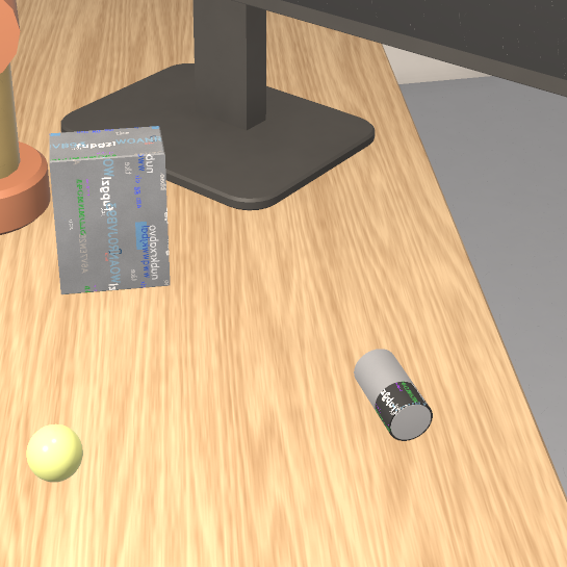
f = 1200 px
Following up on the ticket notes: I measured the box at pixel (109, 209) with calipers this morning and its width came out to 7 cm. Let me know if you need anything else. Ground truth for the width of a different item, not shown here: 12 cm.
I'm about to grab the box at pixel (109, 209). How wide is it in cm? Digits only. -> 7
